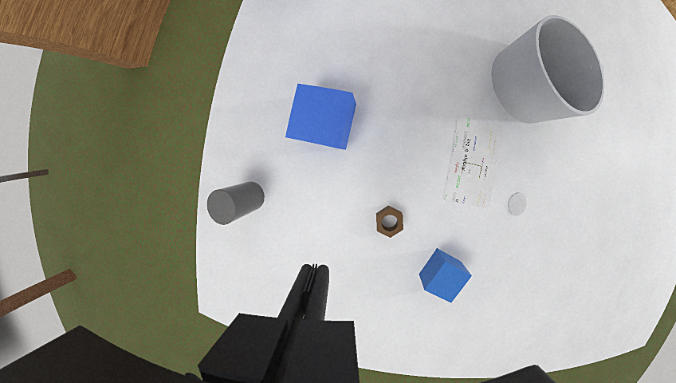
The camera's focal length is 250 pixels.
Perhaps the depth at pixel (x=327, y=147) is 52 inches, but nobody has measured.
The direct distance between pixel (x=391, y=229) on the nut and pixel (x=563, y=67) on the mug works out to 10.3 inches.
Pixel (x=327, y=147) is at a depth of 9.6 inches.
